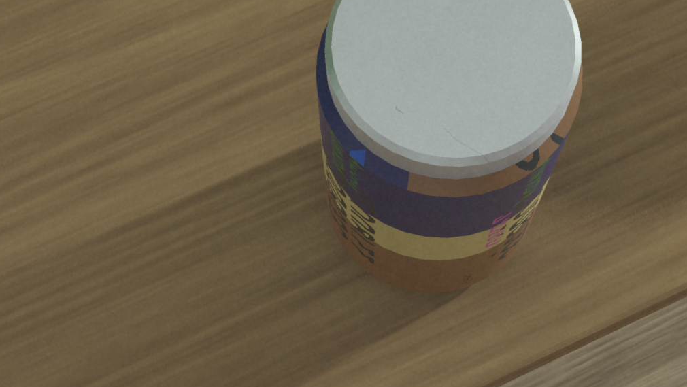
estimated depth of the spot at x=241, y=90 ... 53.5 cm
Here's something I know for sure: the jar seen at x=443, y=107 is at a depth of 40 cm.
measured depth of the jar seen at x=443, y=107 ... 40 cm
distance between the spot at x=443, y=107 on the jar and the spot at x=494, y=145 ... 2 cm
